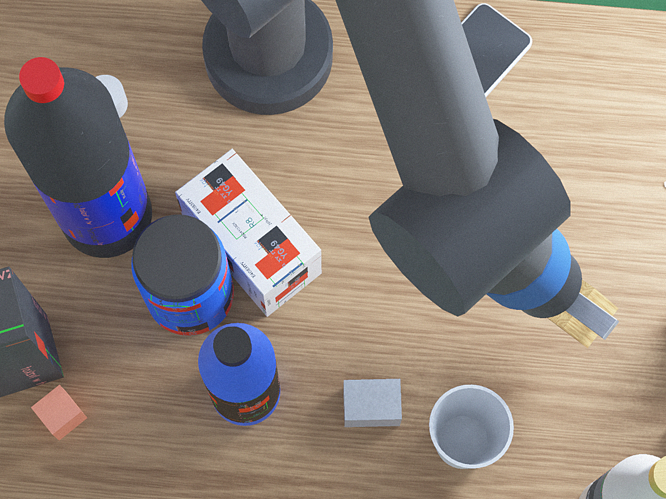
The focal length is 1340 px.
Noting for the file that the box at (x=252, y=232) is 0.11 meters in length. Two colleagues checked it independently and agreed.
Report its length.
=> 0.11 meters
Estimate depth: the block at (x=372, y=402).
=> 0.92 meters
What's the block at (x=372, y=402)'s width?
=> 0.039 meters
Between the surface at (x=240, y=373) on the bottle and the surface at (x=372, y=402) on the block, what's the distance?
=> 0.125 meters
